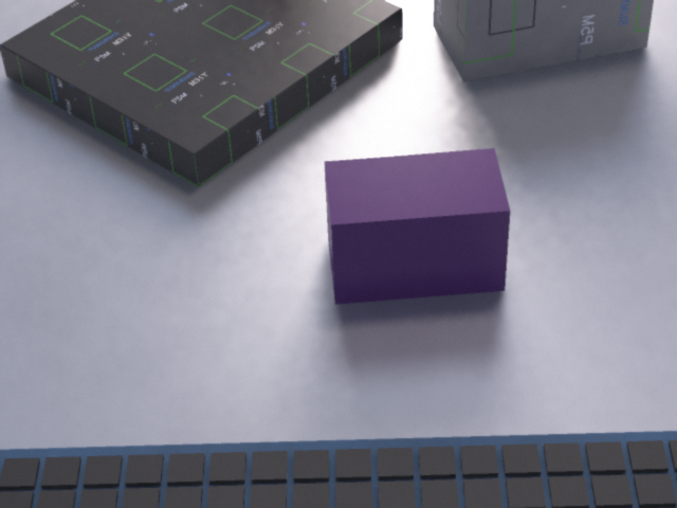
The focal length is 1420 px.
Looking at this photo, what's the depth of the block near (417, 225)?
705 millimeters
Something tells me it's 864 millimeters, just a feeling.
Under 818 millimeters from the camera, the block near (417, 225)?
yes
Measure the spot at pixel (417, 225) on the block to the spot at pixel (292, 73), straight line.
180 millimeters
